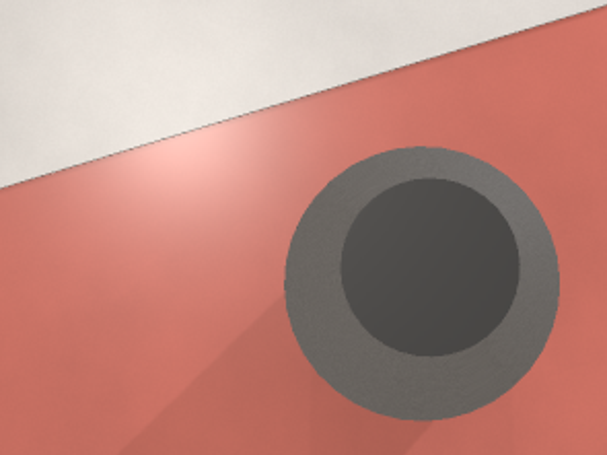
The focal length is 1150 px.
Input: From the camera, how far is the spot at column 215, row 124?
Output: About 0.348 meters.
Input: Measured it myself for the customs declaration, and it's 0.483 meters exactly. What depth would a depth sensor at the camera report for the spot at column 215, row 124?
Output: 0.483 meters, going by the figure you gave.
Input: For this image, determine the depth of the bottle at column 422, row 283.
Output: 0.266 meters from the camera.
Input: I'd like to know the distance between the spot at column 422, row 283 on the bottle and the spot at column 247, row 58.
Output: I get 0.238 meters.
